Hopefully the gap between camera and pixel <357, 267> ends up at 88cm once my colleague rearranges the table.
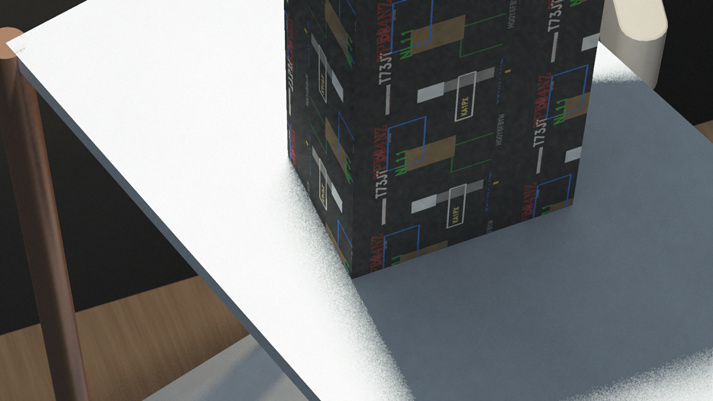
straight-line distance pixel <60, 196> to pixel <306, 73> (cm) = 80
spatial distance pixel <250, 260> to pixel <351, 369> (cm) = 6
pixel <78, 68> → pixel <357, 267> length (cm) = 14
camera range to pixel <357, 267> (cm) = 71
